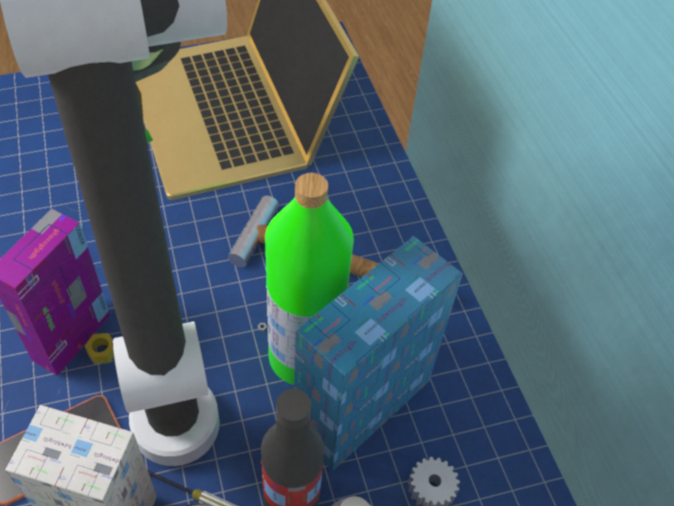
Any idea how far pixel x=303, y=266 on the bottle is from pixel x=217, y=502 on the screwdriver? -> Approximately 0.285 m
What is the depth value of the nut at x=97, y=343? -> Approximately 0.946 m
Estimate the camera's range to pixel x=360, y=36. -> Approximately 2.666 m
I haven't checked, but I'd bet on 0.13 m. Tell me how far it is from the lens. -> Approximately 2.666 m
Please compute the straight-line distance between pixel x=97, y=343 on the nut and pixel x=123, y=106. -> Approximately 0.486 m
